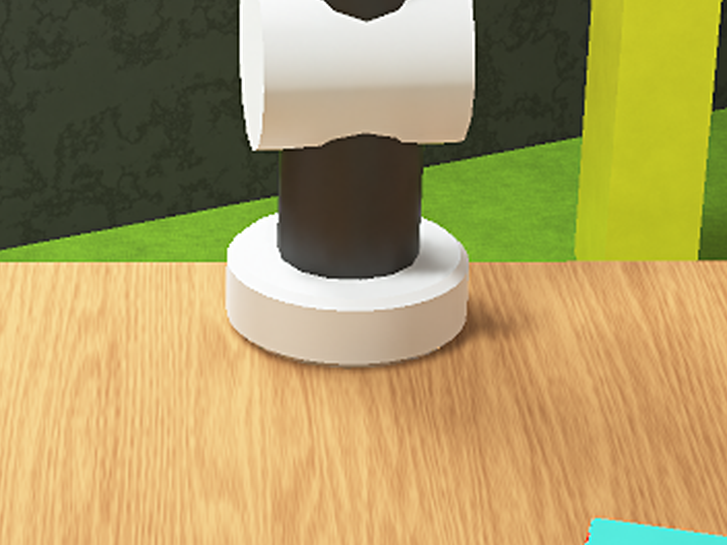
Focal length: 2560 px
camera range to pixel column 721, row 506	1.064 m.
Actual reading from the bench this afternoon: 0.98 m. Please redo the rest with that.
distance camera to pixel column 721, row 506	0.98 m.
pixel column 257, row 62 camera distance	1.041 m.
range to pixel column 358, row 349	1.067 m.
